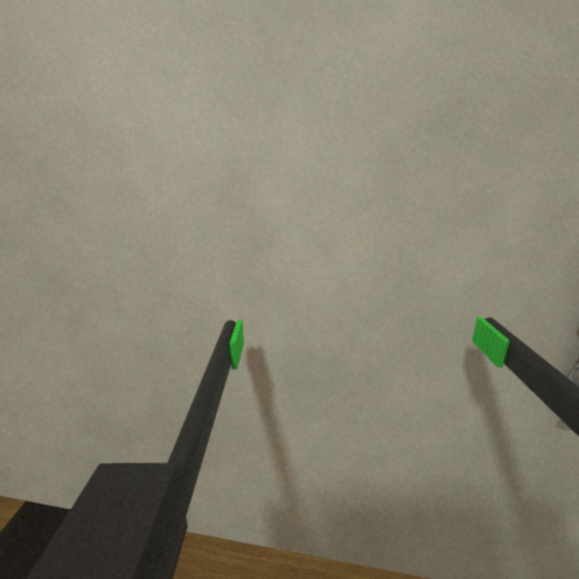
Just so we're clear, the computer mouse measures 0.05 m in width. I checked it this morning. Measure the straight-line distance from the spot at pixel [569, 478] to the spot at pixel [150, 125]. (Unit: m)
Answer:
0.28 m
